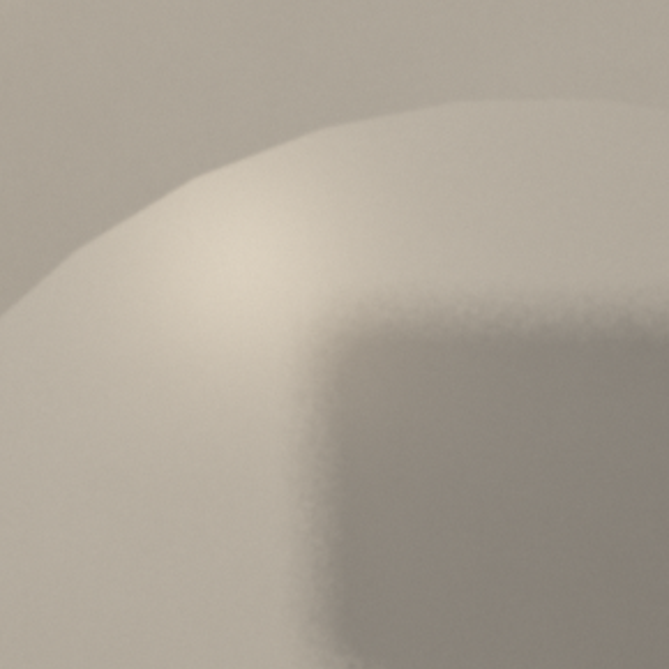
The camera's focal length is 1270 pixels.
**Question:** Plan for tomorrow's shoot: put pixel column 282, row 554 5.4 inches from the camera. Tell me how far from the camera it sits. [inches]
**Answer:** 4.7 inches or so.

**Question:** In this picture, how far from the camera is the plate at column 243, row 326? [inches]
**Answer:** The plate at column 243, row 326 sits about 4.6 inches away.

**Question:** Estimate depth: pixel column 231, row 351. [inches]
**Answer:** It's about 4.6 inches away.

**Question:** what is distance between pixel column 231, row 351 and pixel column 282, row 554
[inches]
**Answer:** Roughly 0.8 inches in a straight line.

